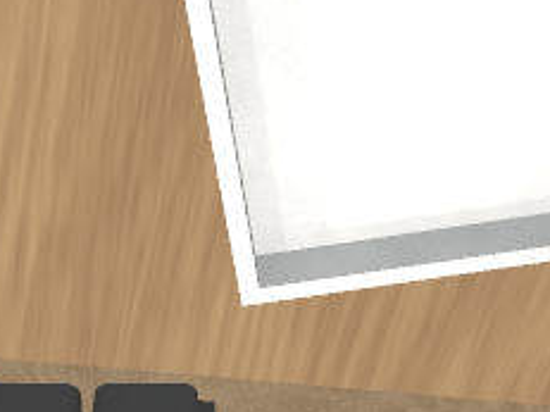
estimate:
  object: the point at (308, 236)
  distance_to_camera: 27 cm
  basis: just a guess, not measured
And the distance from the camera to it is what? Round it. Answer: 29 cm
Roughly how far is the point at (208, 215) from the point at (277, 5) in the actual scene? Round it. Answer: 6 cm
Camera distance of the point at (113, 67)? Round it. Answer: 26 cm
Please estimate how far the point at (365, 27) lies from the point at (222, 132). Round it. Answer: 4 cm
